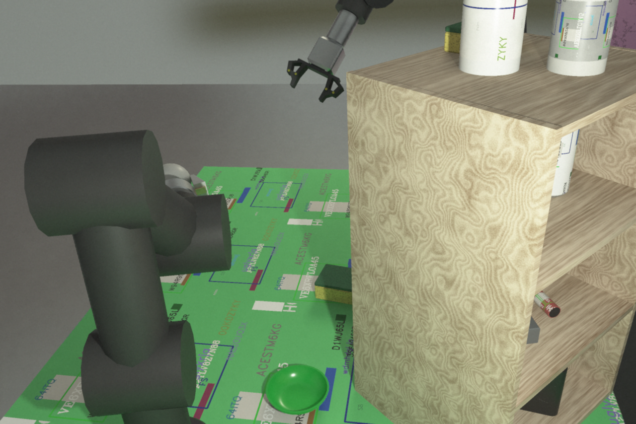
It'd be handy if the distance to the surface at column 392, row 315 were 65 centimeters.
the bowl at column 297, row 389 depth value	89 centimeters
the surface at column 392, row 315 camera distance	73 centimeters
